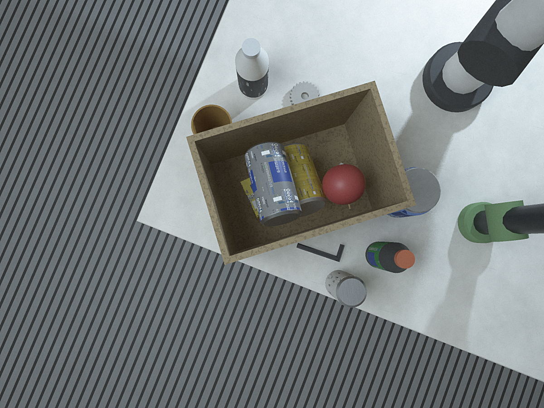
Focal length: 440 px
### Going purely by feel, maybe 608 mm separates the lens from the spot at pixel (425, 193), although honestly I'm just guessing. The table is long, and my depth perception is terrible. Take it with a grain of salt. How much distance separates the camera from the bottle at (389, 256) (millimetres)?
742

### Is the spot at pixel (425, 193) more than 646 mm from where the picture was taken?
Yes

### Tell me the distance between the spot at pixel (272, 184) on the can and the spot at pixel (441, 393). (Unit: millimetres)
1243

